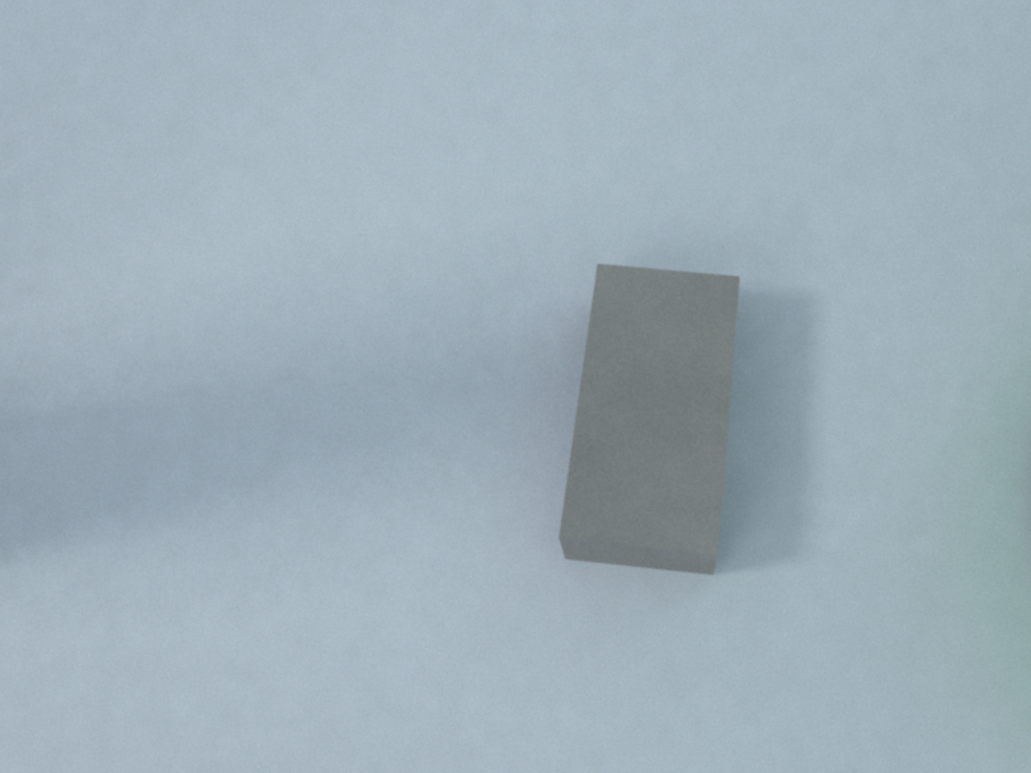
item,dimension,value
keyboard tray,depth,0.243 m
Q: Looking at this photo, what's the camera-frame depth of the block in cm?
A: 24.7
